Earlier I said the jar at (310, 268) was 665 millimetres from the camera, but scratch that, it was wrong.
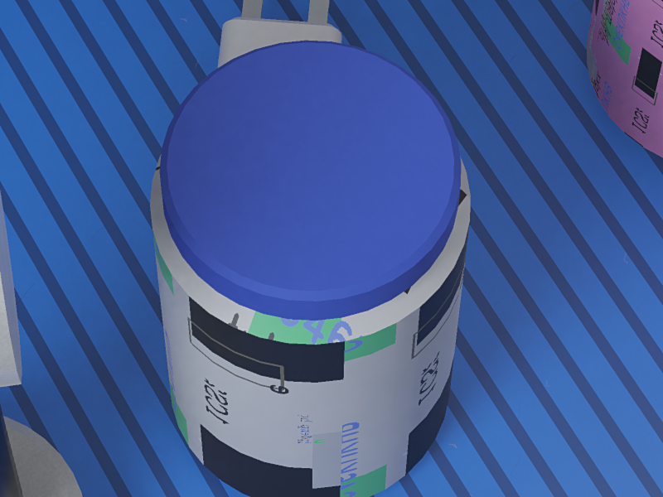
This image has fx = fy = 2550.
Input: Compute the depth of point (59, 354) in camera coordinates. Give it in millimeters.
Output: 799 mm.
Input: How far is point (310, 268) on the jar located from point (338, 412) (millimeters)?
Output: 66 mm.
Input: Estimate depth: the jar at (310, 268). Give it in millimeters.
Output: 658 mm.
